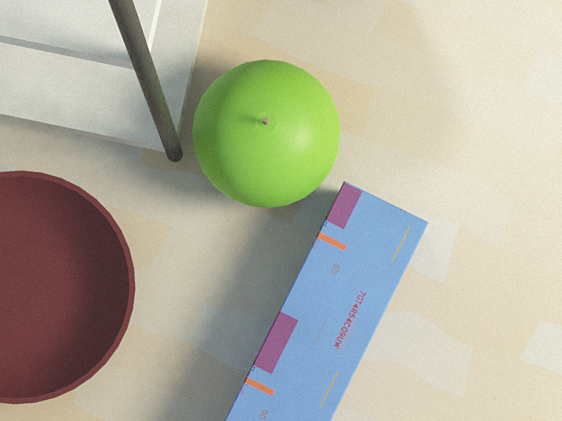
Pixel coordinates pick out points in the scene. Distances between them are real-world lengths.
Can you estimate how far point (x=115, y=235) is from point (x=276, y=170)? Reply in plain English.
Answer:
Around 94 millimetres.
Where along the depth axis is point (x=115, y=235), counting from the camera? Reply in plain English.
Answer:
1148 millimetres.
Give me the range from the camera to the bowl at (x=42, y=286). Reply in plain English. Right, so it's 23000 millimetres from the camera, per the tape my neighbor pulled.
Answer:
I think there's been a mix-up: it looks like 1166 millimetres, not 23000 millimetres.
